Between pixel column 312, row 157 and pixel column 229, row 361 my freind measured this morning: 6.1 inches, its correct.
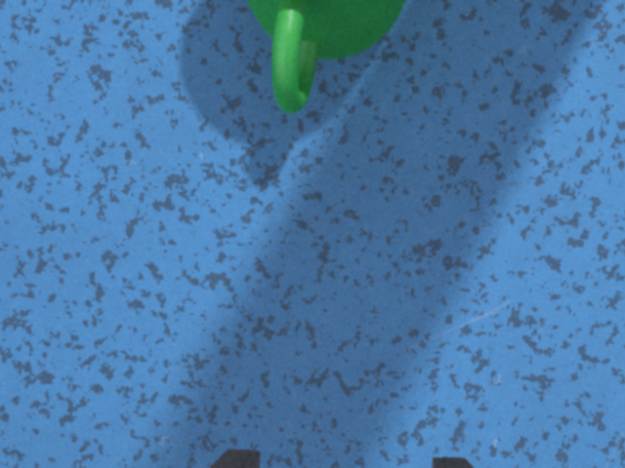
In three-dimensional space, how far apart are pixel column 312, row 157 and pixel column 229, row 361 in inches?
6.1 inches
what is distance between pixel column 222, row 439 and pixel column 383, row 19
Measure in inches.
12 inches
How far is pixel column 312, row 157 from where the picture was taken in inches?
16.1 inches
